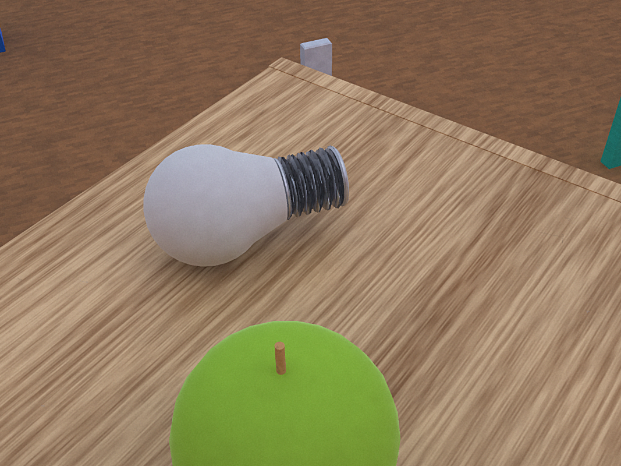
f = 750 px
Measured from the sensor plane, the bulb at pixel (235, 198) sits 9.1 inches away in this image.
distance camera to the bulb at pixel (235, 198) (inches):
9.1
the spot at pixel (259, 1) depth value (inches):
124.6
